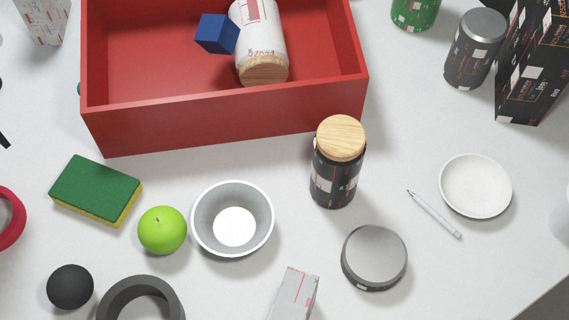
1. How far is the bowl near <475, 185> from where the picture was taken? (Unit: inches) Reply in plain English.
The distance between the lens and the bowl near <475, 185> is 33.4 inches.
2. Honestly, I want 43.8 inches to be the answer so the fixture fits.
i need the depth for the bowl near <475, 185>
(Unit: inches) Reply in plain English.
Along the camera's viewing axis, the bowl near <475, 185> is 33.4 inches out.
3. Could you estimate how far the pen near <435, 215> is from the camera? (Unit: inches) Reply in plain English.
Relative to the camera, the pen near <435, 215> sits at a depth of 32.3 inches.
